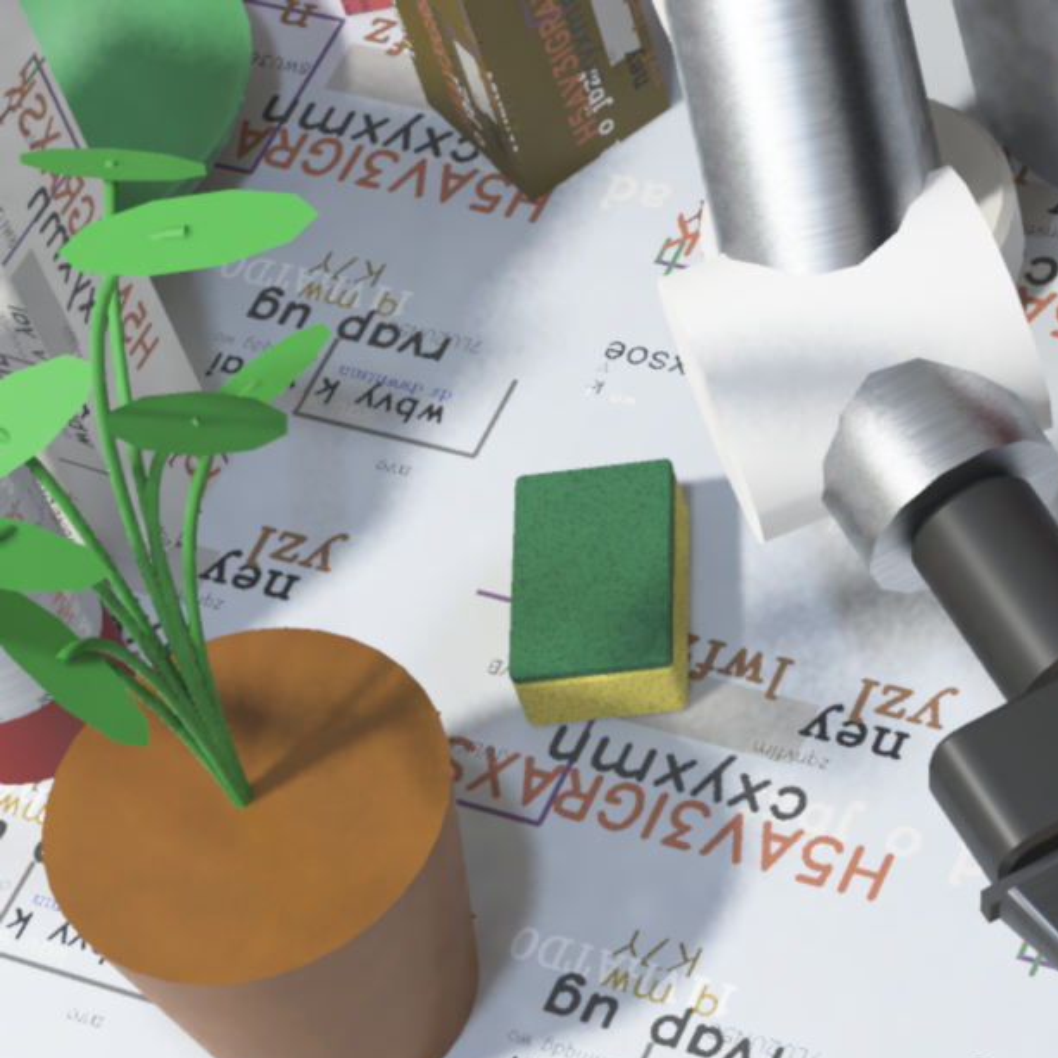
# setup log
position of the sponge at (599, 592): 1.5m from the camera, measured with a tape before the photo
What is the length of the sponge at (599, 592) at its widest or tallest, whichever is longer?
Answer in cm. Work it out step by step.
Depth ≈ 150.0 cm, as given
Edge pixels: (598, 466), (598, 718)
Apparent size = 718 − 466 = 252 px
Focal length ≈ 4140 px
True size = depth × apparent size / focal length = 150.0 × 252 / 4140 = 9.1 cm
